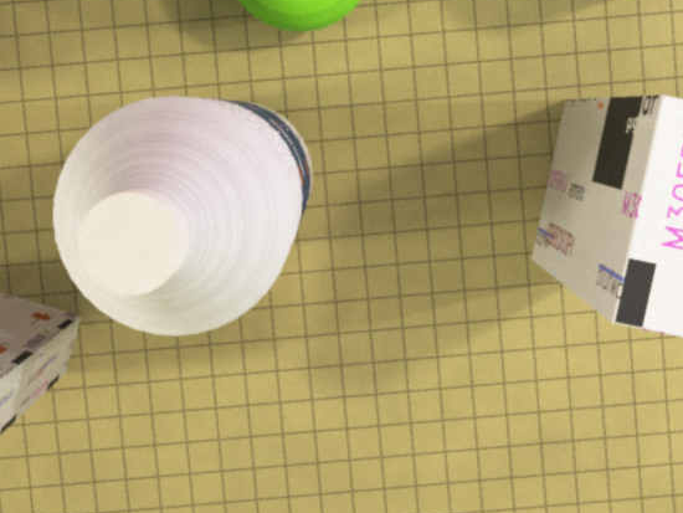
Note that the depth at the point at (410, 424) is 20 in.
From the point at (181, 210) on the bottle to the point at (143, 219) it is 0.6 in.
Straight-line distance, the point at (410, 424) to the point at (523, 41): 7.5 in.
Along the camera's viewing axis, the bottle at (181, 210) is 10.1 in out.
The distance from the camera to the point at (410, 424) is 20 in.
